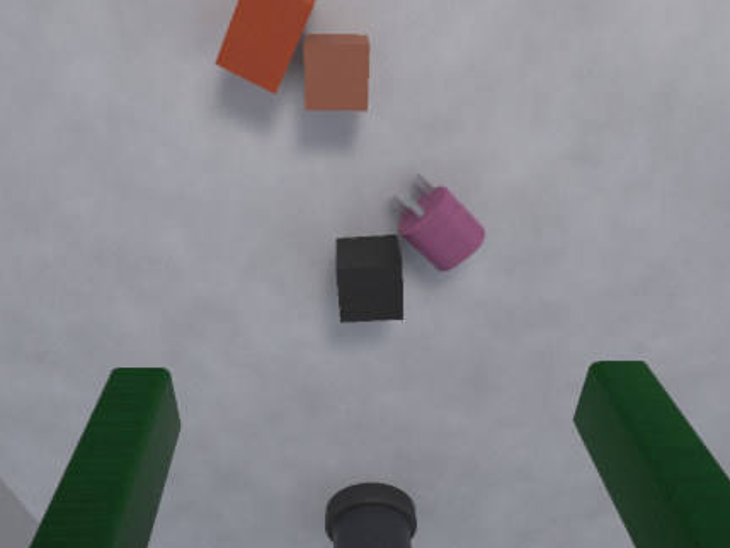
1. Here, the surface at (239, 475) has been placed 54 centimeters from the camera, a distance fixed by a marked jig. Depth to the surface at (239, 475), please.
54 centimeters.
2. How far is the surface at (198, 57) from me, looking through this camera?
About 34.3 centimeters.
